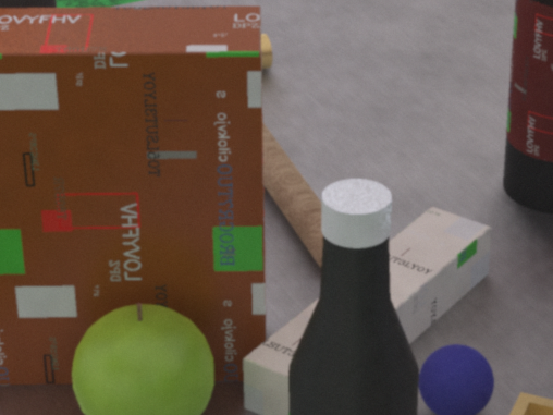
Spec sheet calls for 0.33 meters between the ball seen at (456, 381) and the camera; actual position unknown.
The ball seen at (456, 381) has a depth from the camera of 0.971 meters.
